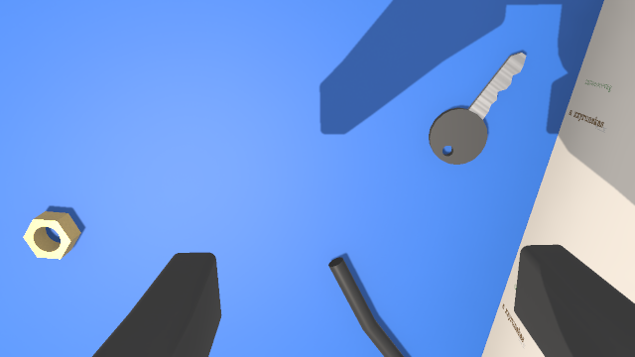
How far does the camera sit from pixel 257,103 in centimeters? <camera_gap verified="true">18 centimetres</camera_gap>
18
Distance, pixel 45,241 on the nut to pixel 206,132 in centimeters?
7.9
